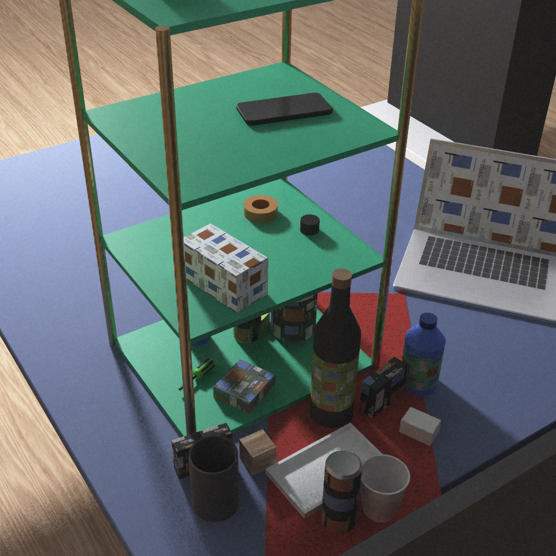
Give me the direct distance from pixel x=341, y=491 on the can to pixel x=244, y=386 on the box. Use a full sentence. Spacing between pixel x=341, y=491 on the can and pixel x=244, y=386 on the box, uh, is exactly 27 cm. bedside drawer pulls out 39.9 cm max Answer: The vector from pixel x=341, y=491 on the can to pixel x=244, y=386 on the box has a length of 27 cm.
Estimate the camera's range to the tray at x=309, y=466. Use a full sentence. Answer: In camera coordinates, the tray at x=309, y=466 has a depth of 113.4 cm.
